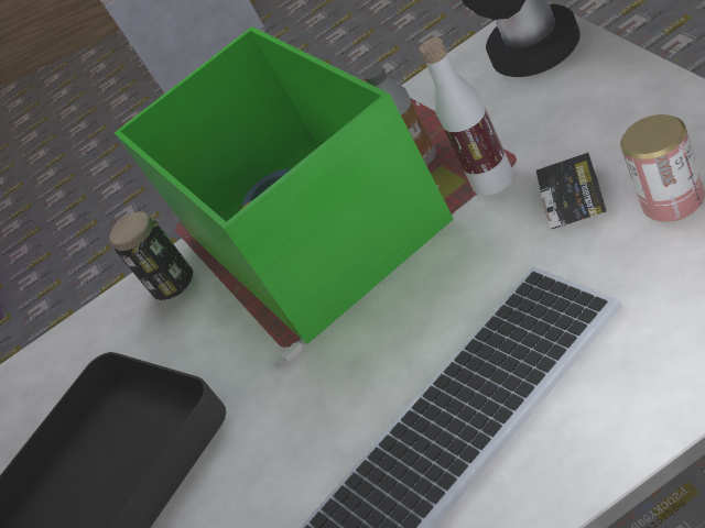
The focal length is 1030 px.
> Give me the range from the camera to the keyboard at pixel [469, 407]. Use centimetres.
112.8
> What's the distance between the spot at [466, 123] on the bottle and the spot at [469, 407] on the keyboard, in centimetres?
38
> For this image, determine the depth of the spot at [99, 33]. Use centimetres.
402.4
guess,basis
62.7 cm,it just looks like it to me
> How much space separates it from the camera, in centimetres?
402.4
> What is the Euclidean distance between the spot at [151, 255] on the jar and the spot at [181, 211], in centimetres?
7.6
